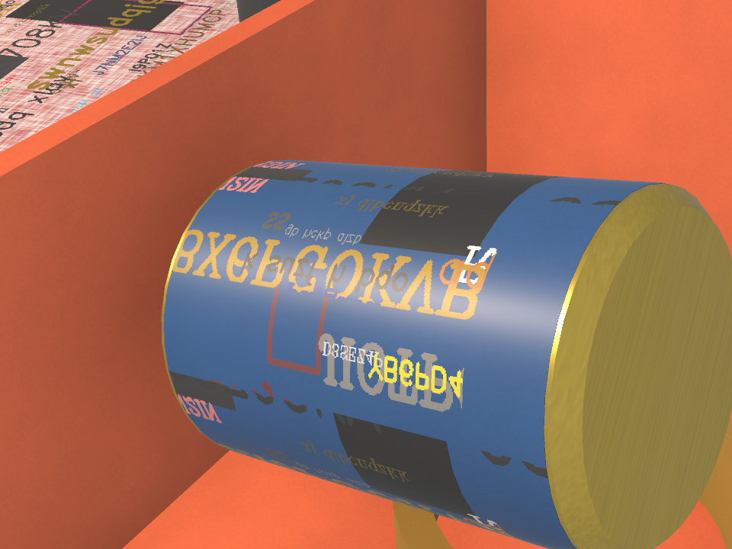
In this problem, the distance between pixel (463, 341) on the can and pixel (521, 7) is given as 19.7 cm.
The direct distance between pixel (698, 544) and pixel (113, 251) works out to 16.6 cm.
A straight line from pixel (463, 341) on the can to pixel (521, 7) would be 19.7 cm long.
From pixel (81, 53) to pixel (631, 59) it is 32.3 cm.
